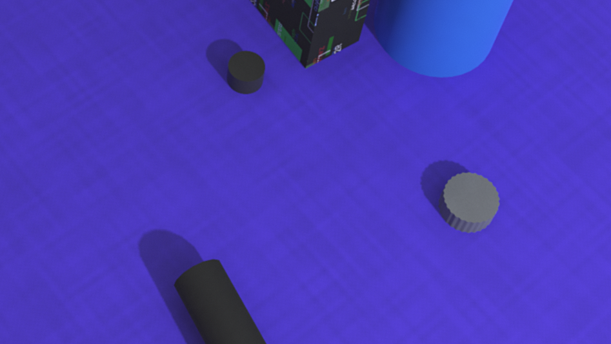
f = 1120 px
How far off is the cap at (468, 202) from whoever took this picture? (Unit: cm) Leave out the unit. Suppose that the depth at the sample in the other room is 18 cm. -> 56.9
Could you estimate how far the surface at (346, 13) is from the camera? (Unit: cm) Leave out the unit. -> 58.6
